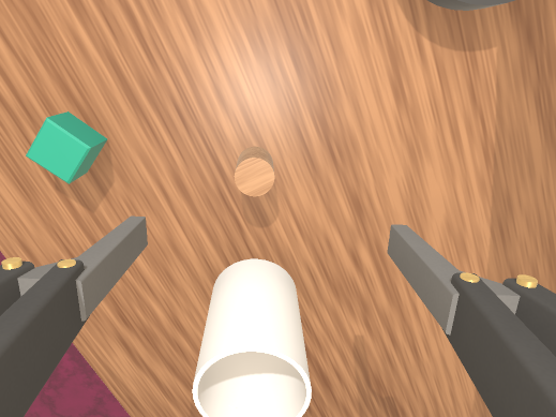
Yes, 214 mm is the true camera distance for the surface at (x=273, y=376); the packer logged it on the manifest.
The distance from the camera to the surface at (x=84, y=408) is 1000 mm.
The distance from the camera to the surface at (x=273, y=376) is 214 mm.
